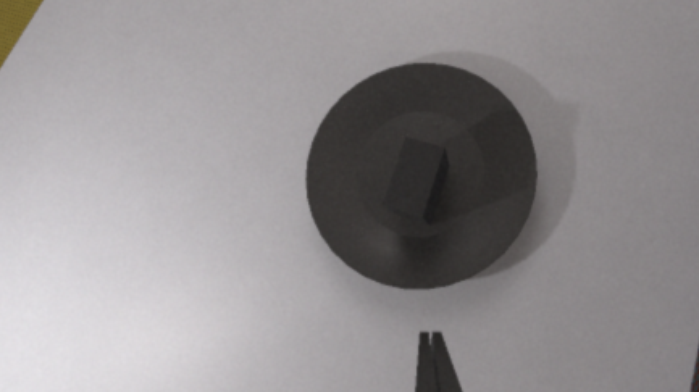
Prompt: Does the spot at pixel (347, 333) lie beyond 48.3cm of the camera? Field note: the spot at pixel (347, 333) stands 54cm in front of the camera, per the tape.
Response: Yes.

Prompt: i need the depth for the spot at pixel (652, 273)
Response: It's 43.7cm away.

